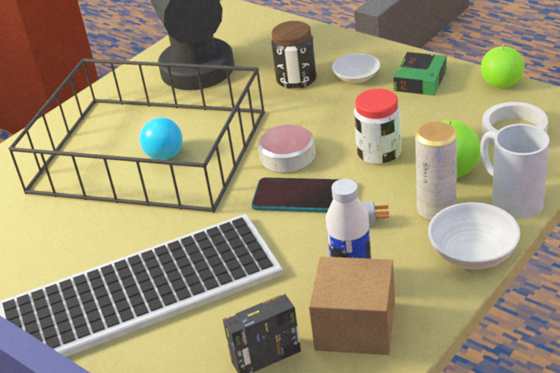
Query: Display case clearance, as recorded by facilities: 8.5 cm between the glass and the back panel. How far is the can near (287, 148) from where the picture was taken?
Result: about 136.8 cm
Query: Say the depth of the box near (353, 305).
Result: about 104.7 cm
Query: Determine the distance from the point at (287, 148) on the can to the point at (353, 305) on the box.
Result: about 38 cm
